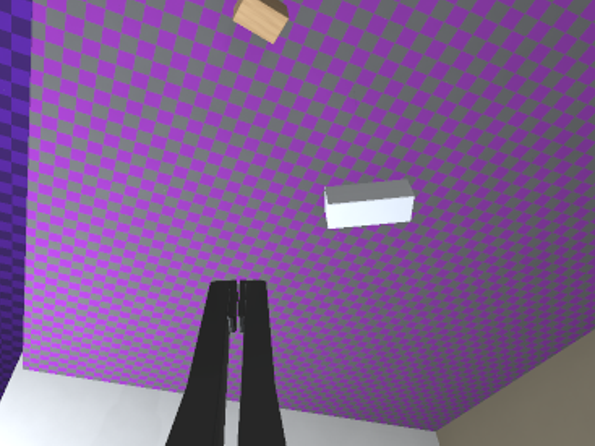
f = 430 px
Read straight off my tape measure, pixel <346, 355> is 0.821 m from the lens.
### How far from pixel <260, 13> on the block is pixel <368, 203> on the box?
It comes to 0.251 m.

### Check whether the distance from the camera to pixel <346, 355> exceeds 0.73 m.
Yes

